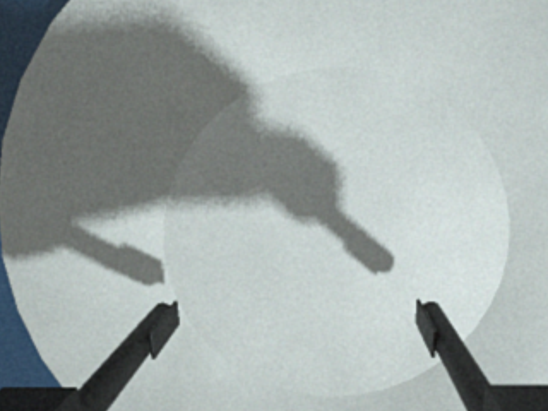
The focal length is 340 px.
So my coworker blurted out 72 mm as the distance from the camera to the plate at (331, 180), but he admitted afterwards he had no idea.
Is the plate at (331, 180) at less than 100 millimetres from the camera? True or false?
False
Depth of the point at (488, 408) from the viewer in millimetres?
About 73 millimetres
